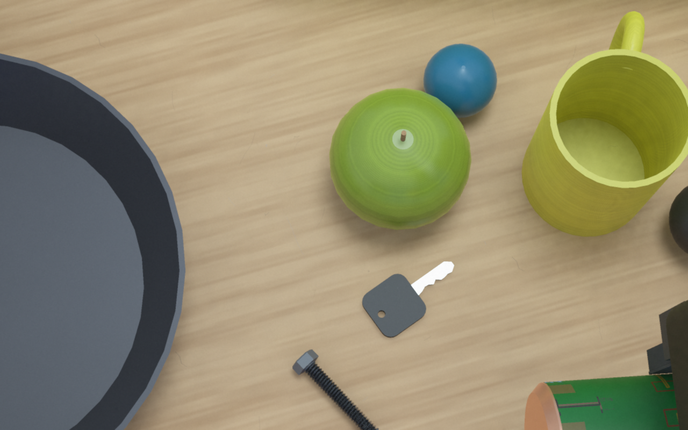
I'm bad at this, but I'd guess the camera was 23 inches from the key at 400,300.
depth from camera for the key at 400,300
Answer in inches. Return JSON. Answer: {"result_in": 27}
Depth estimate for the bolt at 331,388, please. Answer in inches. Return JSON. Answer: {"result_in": 26}
